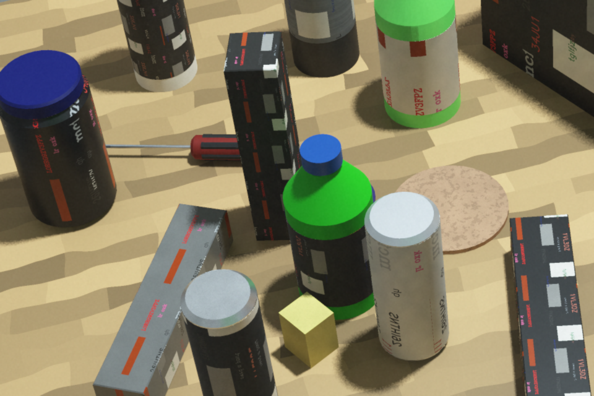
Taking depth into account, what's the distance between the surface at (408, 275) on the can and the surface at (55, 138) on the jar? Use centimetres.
31.7 cm
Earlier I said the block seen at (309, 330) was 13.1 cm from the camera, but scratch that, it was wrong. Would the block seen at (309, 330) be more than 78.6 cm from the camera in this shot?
yes
